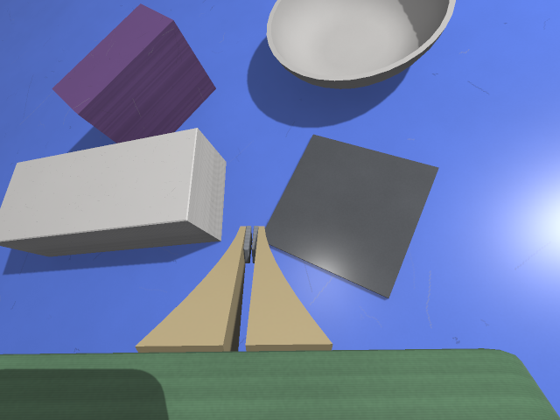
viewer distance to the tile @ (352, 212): 15.9 centimetres.
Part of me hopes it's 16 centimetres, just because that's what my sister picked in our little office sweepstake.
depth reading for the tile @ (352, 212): 15.9 centimetres.
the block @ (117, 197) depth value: 15.9 centimetres.
